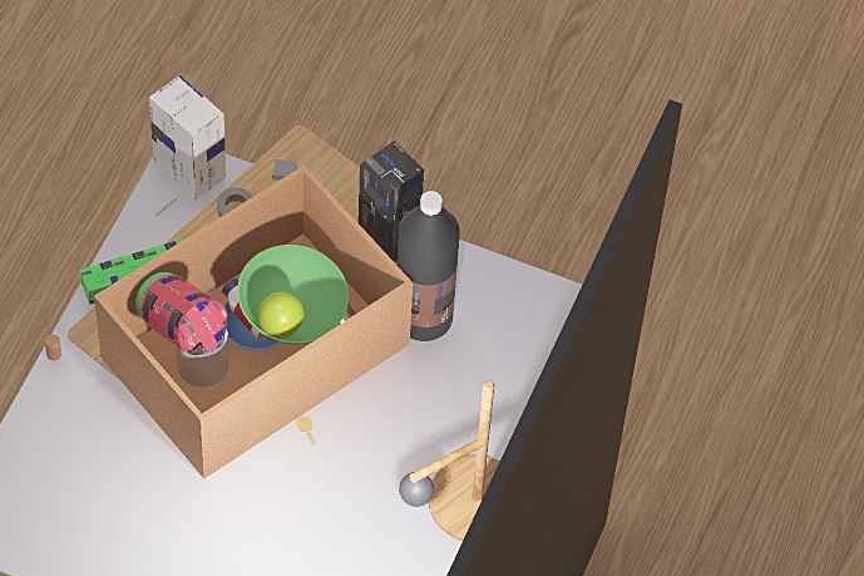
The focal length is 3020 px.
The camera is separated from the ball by 4.17 m.
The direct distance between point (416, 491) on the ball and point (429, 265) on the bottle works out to 0.36 m.
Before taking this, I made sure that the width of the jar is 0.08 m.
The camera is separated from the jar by 4.16 m.
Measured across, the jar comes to 0.08 m.
